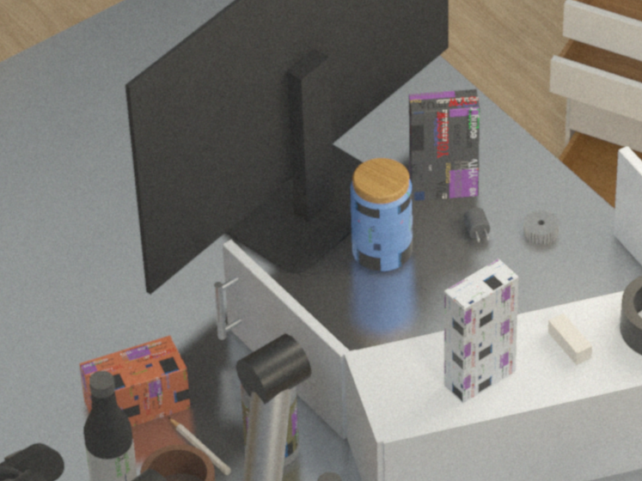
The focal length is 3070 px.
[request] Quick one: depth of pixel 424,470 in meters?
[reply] Approximately 3.79 meters.
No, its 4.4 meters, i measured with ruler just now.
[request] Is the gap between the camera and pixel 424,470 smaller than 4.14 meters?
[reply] nope
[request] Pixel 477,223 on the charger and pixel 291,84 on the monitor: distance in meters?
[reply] 0.39 meters
